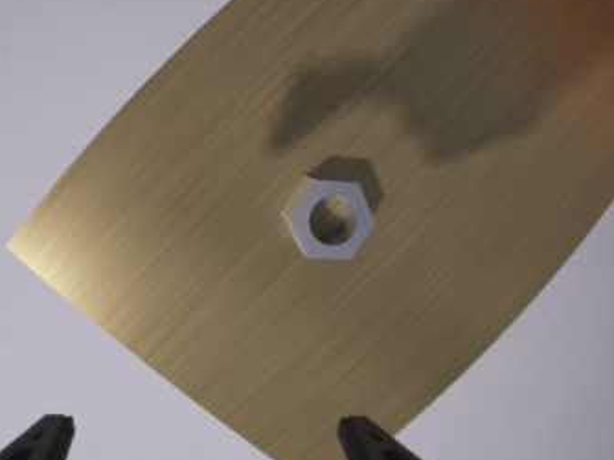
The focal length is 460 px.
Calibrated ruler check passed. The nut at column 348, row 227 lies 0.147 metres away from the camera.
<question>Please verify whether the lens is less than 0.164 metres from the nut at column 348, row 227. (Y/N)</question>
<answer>Y</answer>
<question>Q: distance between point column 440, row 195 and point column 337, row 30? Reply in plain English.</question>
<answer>Going straight from point column 440, row 195 to point column 337, row 30 covers 0.066 metres.</answer>
